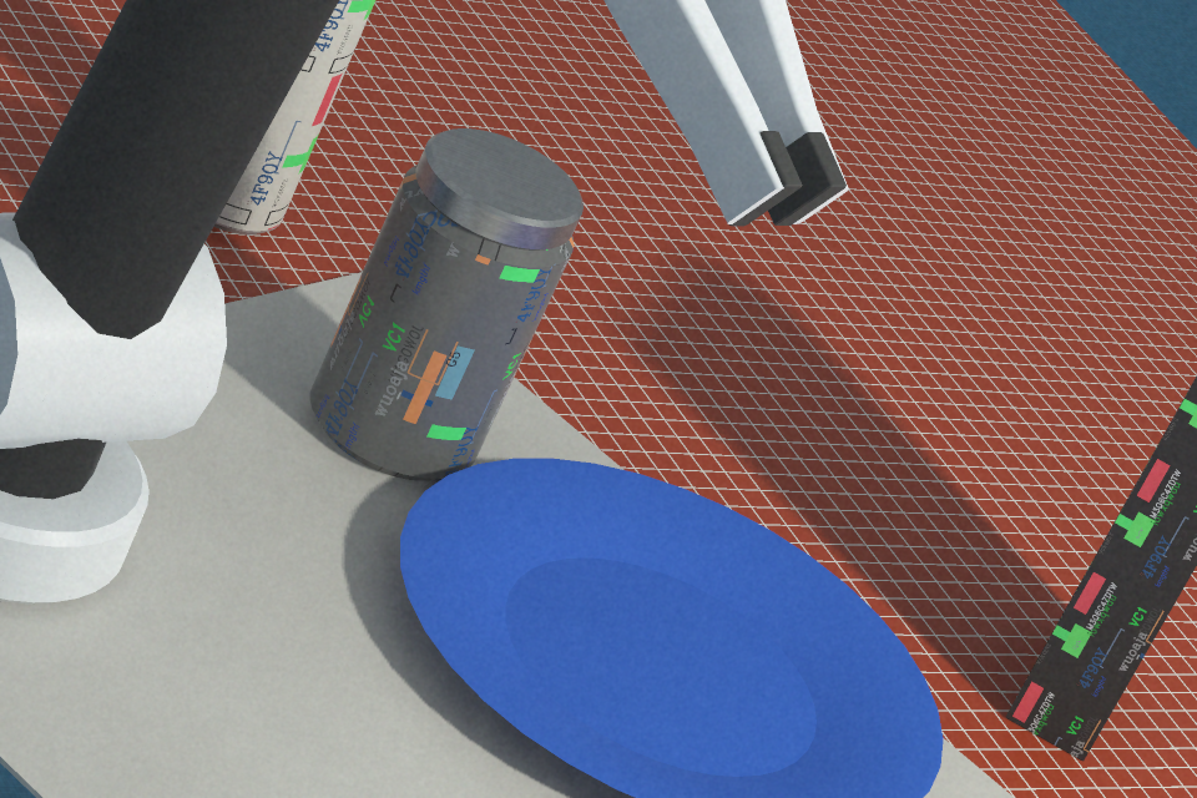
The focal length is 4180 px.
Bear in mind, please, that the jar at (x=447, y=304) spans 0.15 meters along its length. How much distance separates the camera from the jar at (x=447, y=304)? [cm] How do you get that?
Real size = 15.0 cm (as stated)
Edges: (371, 466), (520, 144)
Size in pixels = √((520 - 371)² + (466 - 144)²) = 355 px
Depth = focal length · real size / size in pixels = 4180 · 15.0 / 355 = 176.6 cm
